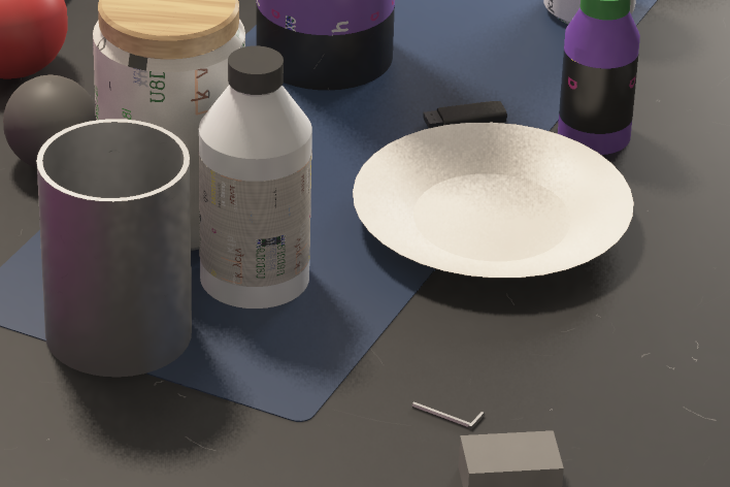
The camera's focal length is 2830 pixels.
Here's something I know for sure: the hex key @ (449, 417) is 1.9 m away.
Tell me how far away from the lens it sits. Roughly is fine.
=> That's 1.9 m.
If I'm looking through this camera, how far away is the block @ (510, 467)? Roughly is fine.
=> Depth: 1.8 m.
